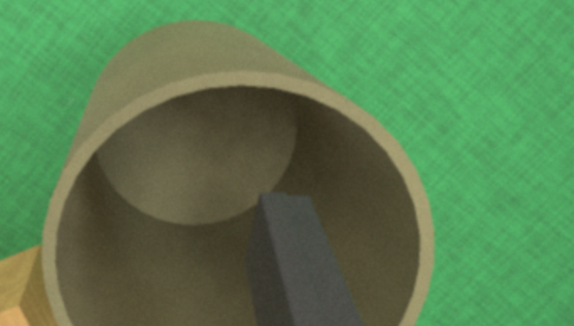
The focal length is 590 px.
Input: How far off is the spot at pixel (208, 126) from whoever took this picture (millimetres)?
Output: 235 mm
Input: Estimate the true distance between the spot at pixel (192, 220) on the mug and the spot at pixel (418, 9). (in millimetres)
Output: 121 mm
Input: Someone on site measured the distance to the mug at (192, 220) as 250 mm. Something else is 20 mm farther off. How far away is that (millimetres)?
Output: 270 mm
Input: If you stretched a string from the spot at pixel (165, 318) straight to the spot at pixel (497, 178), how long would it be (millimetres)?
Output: 159 mm
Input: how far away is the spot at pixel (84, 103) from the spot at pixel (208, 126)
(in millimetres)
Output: 51 mm
